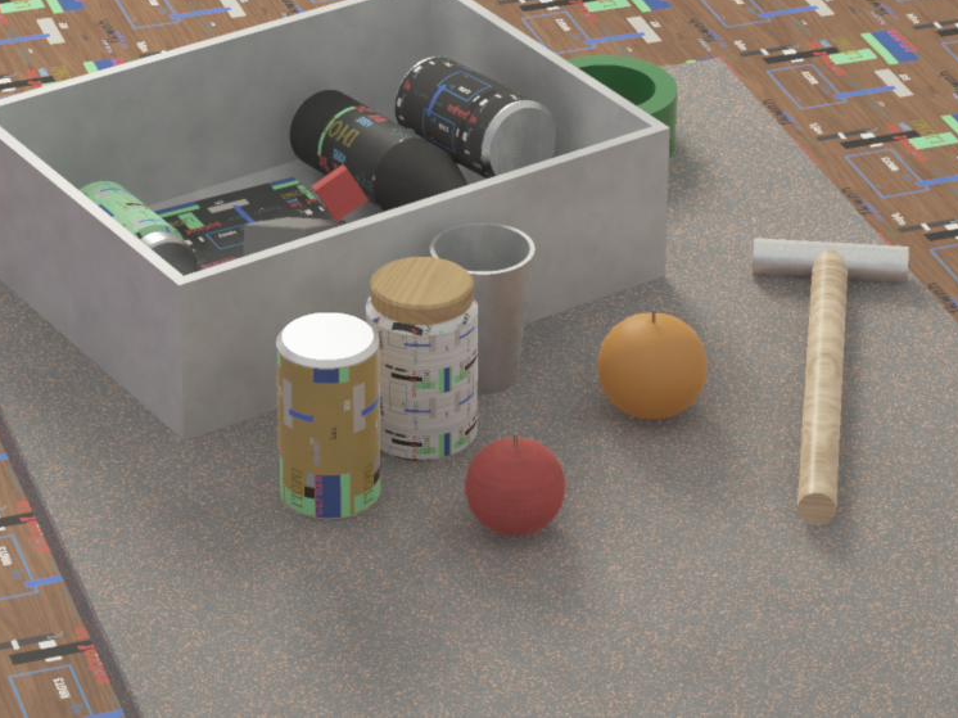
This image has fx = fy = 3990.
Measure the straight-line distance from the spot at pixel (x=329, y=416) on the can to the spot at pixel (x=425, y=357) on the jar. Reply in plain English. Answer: The vector from the spot at pixel (x=329, y=416) on the can to the spot at pixel (x=425, y=357) on the jar has a length of 0.09 meters.
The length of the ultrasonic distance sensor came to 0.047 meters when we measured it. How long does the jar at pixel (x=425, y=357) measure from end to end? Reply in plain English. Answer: The true length of the jar at pixel (x=425, y=357), not its pixel size, is 0.13 meters.
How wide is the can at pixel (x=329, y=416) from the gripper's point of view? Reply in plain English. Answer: The can at pixel (x=329, y=416) measures 0.06 meters across.
